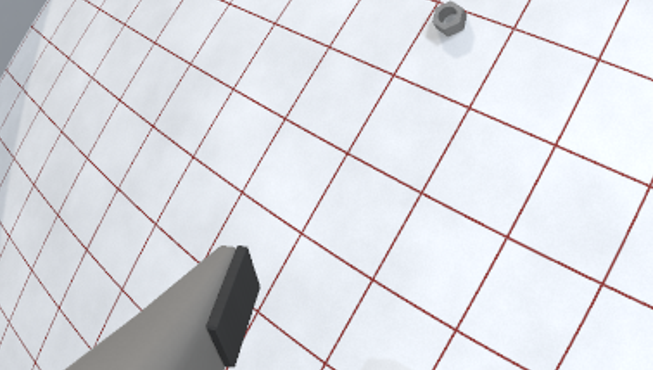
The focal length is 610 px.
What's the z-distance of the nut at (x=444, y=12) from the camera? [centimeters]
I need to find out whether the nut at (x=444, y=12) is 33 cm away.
25.4 cm.
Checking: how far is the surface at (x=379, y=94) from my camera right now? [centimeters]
26.2 cm.
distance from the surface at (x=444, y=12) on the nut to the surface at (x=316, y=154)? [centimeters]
8.4 cm.
